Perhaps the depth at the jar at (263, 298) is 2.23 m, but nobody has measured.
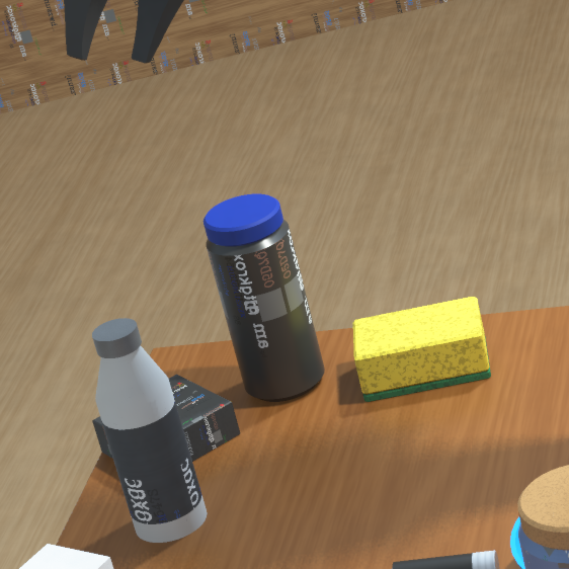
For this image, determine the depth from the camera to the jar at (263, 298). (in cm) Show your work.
True size: about 15.3 cm
Edges: (237, 196), (288, 399)
Size in the image = sqrt((288 - 237)^2 + (399 - 196)^2) = 209 px
Focal length: about 2260 px
Distance from the camera = focal length * true size / size in the image = 2260 * 15.3 / 209 = 165.4 cm
